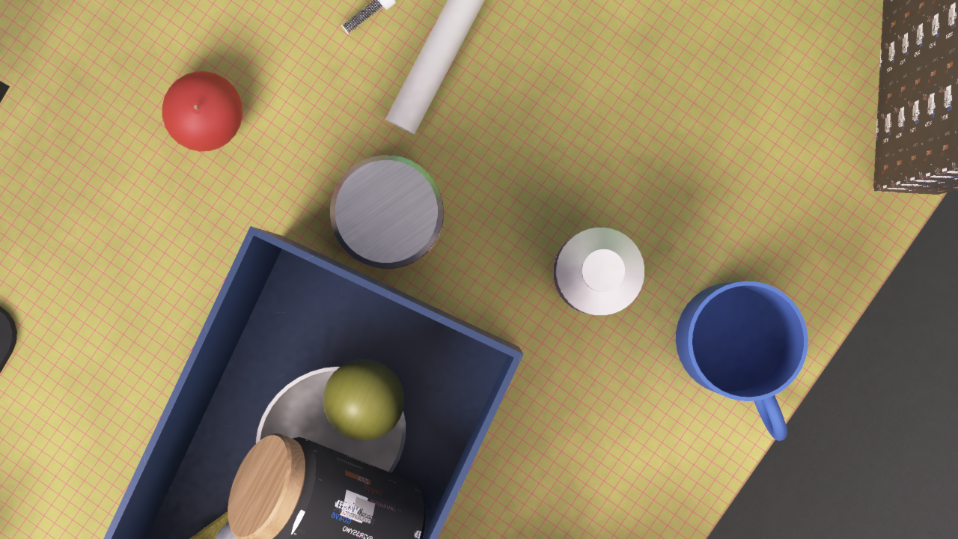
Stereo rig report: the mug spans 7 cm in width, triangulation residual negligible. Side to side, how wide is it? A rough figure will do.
7 cm
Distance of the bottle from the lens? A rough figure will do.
about 112 cm
